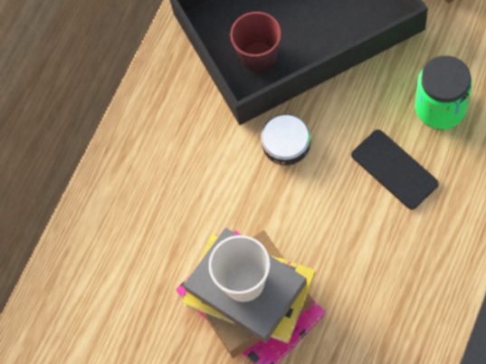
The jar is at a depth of 1.92 m.
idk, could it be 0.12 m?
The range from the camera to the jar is 1.92 m.
